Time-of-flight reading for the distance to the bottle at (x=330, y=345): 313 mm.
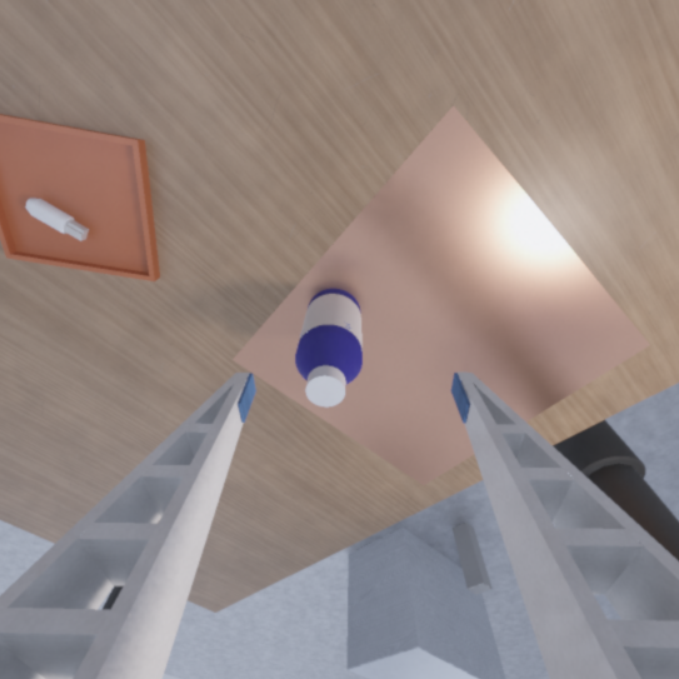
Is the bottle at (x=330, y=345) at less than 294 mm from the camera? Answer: No
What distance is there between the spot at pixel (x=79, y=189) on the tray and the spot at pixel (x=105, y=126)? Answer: 71 mm
